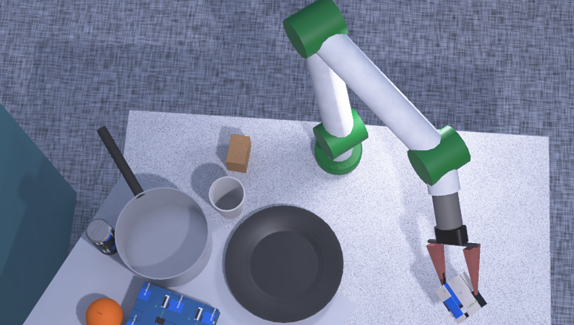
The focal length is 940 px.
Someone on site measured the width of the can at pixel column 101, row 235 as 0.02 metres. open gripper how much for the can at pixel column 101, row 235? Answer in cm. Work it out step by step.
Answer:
True span ≈ 2.0 cm (from the question)
There's nothing to calculate: the width is 2.0 cm.
